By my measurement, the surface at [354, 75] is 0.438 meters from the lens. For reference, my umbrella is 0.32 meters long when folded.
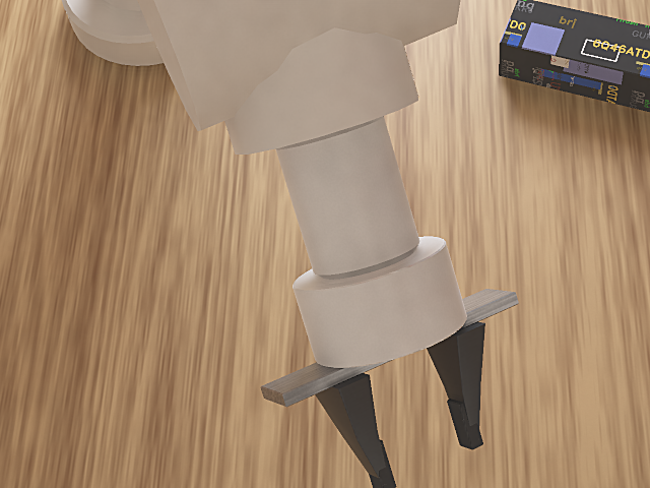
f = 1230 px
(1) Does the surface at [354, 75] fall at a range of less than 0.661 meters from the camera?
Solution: Yes.
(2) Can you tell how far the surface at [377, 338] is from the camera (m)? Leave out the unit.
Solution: 0.458
